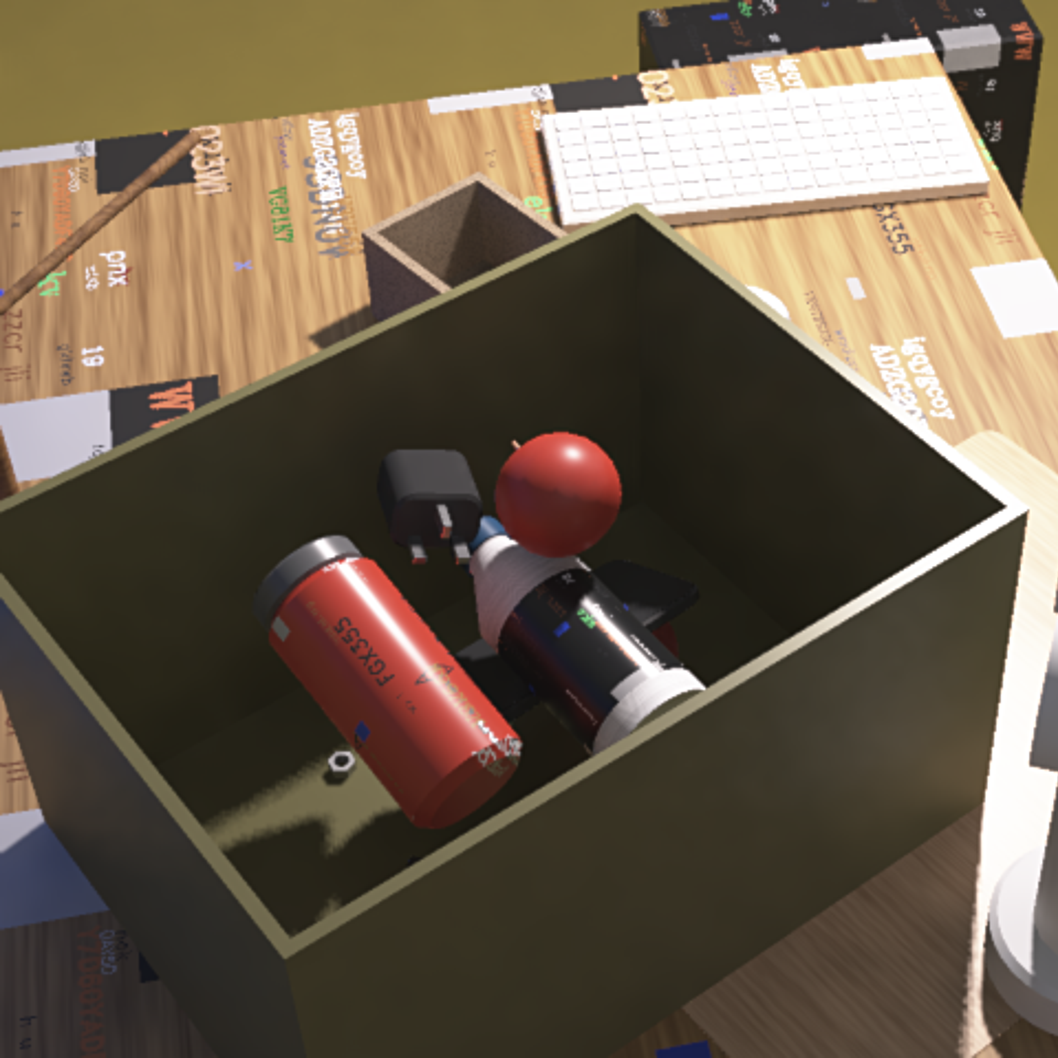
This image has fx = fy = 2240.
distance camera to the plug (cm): 110.8
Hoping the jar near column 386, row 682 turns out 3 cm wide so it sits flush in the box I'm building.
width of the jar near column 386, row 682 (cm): 6.1
